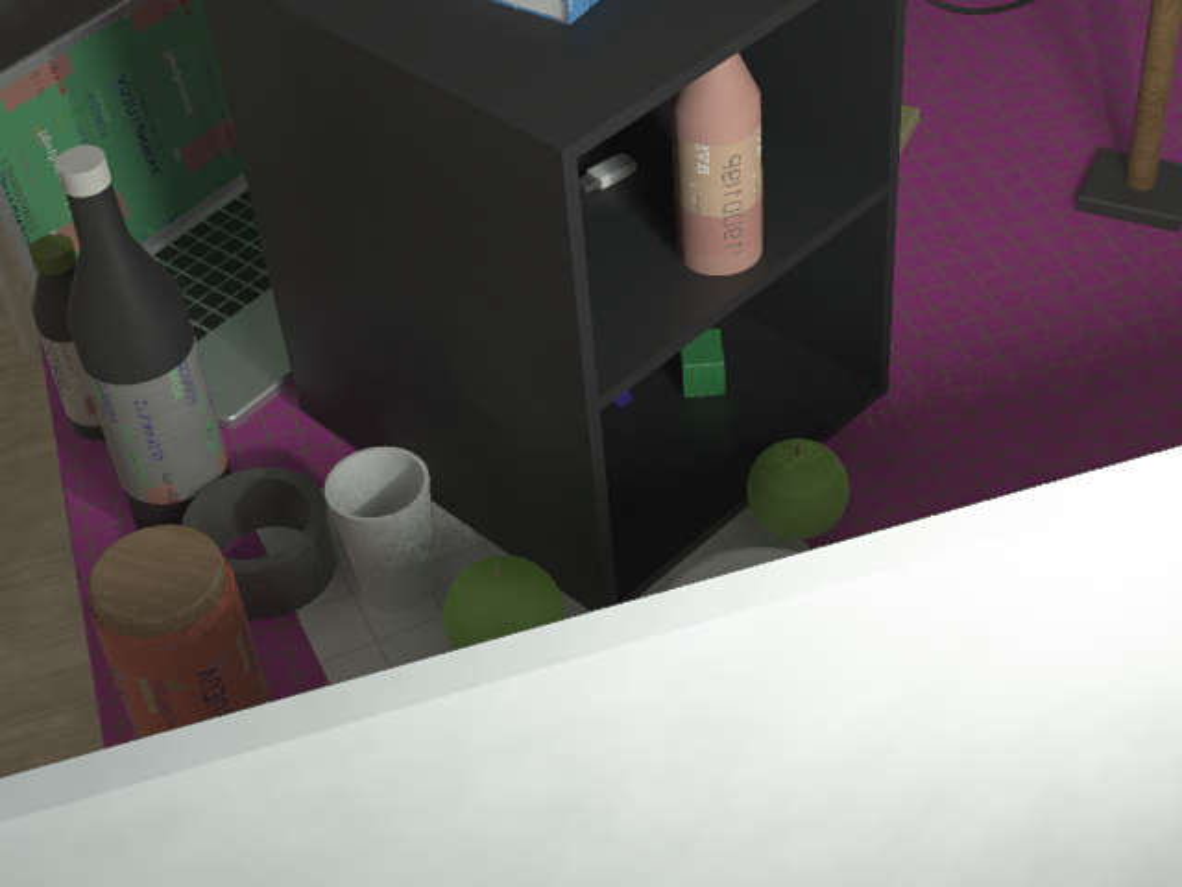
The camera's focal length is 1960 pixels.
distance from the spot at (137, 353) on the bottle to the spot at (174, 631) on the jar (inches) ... 8
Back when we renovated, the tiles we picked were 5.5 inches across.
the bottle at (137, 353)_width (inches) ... 3
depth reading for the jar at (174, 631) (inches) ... 44
